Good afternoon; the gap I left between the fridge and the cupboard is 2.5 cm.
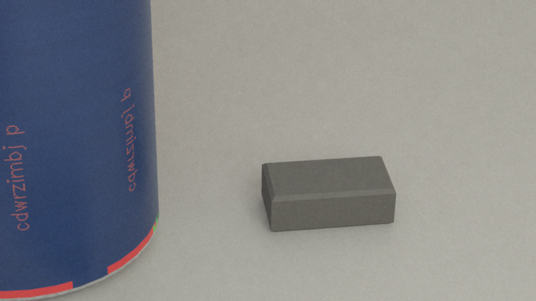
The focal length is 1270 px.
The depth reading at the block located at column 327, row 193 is 36 cm.
